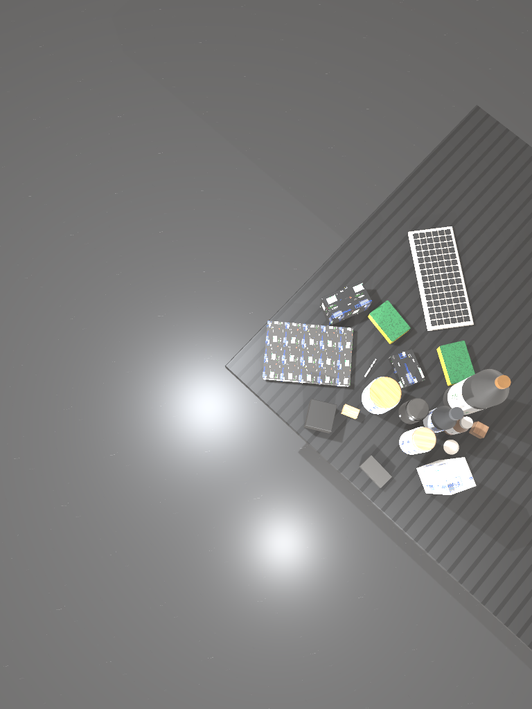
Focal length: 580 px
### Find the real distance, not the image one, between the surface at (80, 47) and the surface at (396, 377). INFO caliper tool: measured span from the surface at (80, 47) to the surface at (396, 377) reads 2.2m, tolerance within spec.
2.2m

